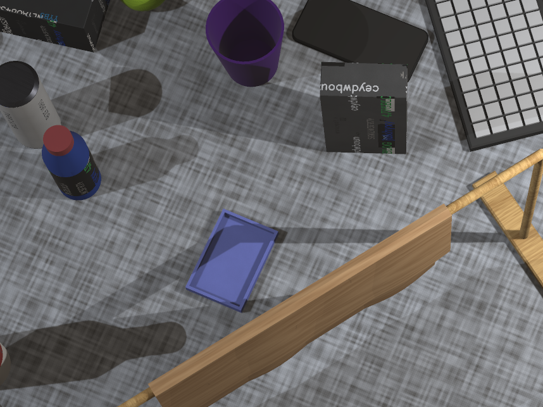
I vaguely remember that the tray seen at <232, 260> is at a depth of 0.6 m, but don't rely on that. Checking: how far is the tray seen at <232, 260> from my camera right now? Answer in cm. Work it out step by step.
True span ≈ 9.9 cm
Opposite edges: (213, 300), (250, 220)
Span in pixels = √((250 − 213)² + (300 − 220)²) = 88 px
Focal length ≈ 1760 px
Distance from the camera = focal length × true span ÷ span in pixels = 1760 × 9.9 ÷ 88 = 198.0 cm
